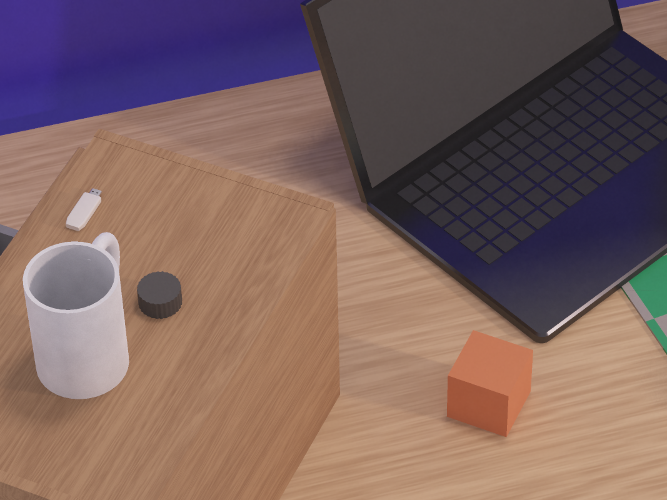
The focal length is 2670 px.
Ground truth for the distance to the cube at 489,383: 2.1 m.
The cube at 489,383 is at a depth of 2.1 m.
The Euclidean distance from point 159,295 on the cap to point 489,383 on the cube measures 0.31 m.
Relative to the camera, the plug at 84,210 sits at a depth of 1.99 m.
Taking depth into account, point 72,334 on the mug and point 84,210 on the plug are 0.19 m apart.
